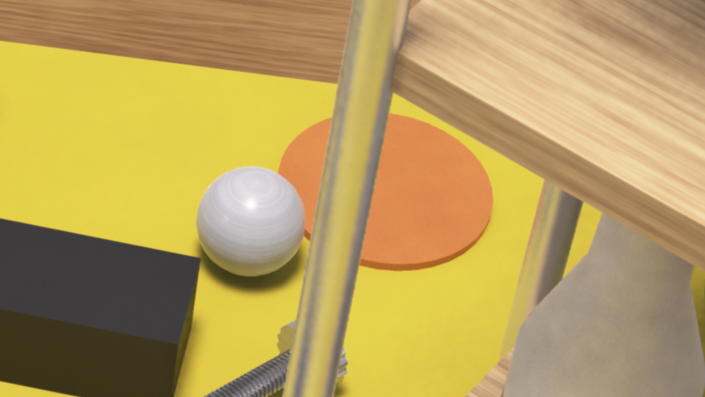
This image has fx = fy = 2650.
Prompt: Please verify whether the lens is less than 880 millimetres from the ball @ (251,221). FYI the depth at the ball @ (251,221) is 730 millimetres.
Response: yep

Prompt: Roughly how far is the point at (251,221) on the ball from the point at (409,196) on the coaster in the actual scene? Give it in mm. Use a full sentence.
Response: The straight-line distance between the point at (251,221) on the ball and the point at (409,196) on the coaster is 67 millimetres.

